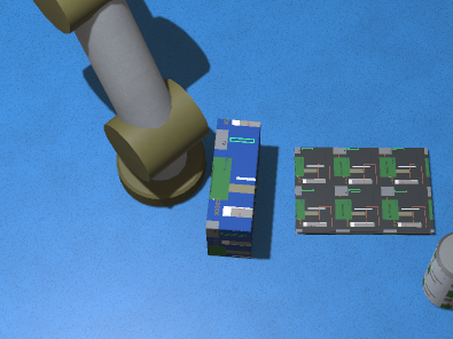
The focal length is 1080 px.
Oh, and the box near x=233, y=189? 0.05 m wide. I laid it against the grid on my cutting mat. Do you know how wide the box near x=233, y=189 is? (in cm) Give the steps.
True size ≈ 5.0 cm (as stated)
There's nothing to calculate: the width is 5.0 cm.
